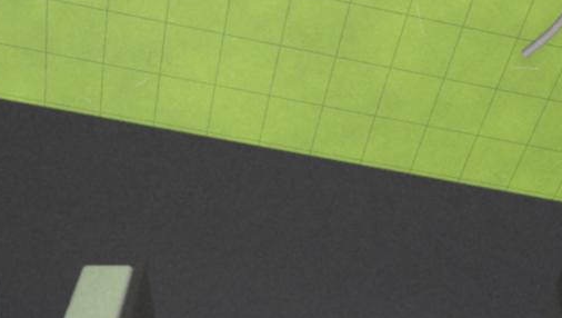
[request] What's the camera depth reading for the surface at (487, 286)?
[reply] 59.2 inches
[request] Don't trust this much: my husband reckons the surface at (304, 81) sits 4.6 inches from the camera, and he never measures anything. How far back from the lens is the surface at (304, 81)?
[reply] 17.4 inches
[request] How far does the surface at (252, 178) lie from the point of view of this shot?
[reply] 53.5 inches
